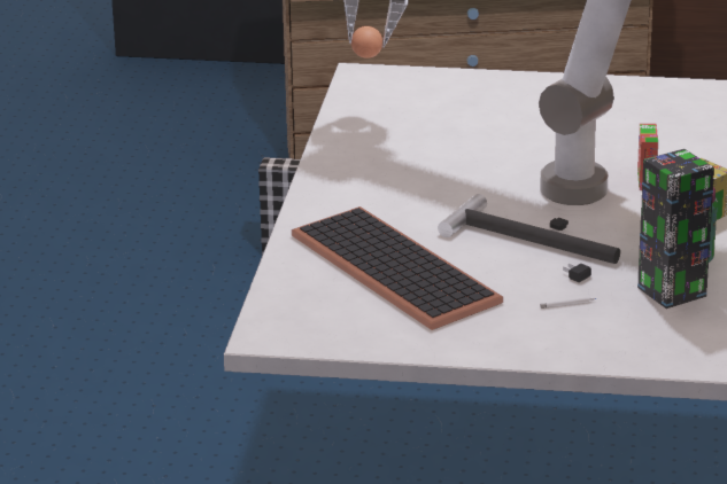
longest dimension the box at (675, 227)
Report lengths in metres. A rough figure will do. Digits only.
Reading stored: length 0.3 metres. 0.3
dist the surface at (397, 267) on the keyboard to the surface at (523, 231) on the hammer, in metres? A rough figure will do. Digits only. 0.3
